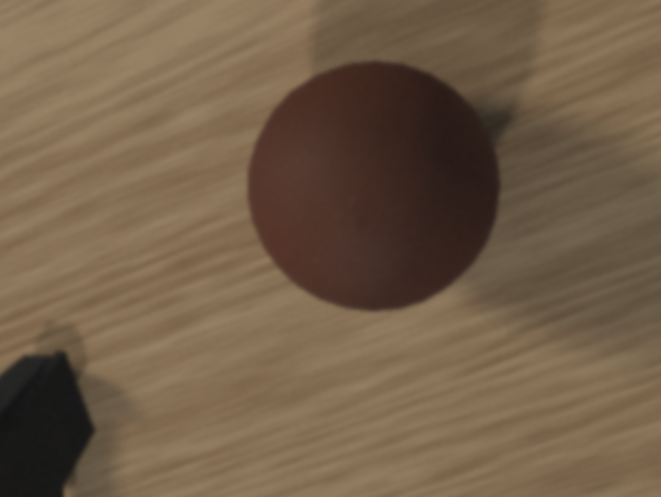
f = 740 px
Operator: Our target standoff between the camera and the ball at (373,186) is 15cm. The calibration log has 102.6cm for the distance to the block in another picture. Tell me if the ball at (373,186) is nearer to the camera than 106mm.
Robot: nope
